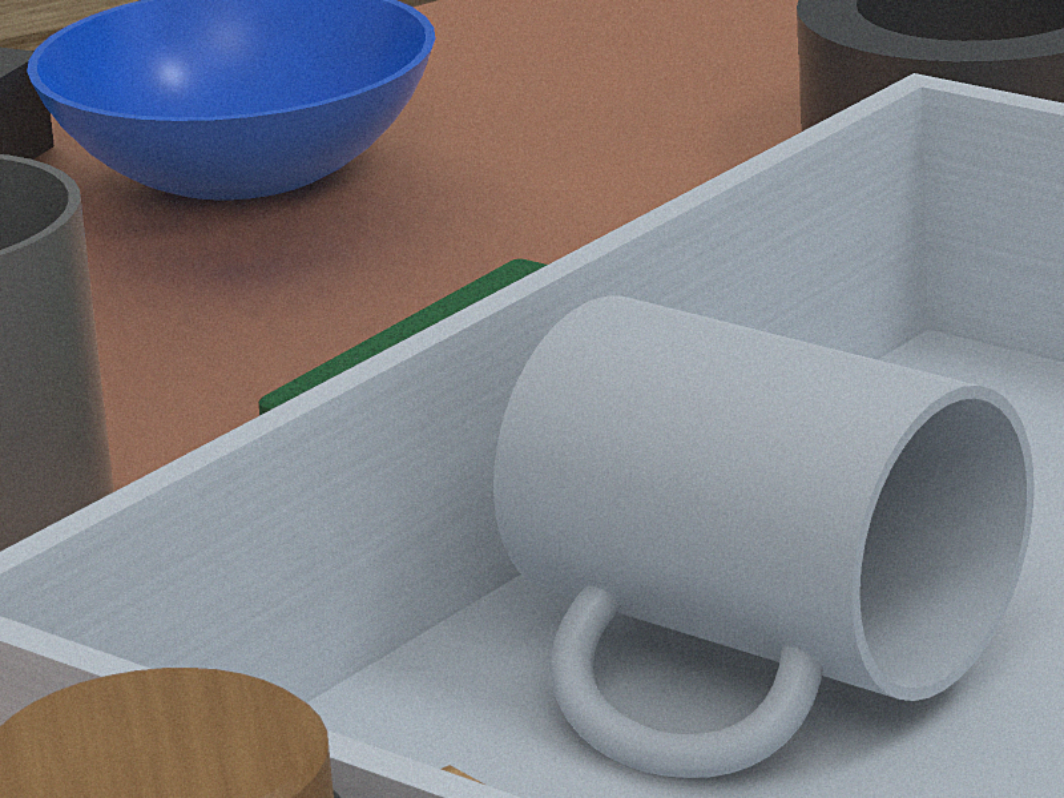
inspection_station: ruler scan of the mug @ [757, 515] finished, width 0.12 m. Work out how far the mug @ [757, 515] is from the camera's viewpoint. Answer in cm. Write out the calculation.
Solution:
Real size = 12.0 cm (given)
Opposite edges: (494, 499), (998, 625)
Size in the image = sqrt((998 - 494)**2 + (625 - 499)**2) = 520 px
Focal length ~ 4170 px
Distance from the camera = focal length * real size / size in the image = 4170 * 12.0 / 520 = 96.2 cm
